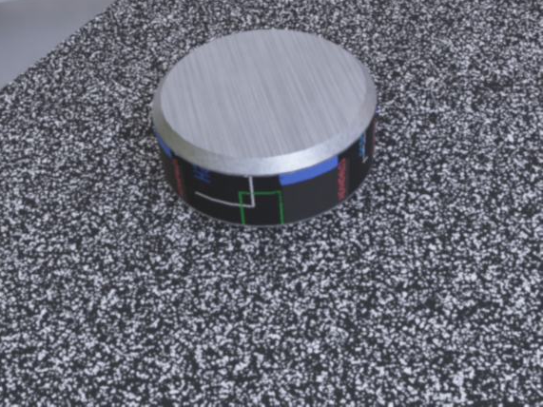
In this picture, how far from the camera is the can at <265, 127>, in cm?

The can at <265, 127> sits 28.8 centimetres from the camera.

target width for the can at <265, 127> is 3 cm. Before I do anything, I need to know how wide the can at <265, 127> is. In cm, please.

The can at <265, 127> measures 8.1 centimetres across.

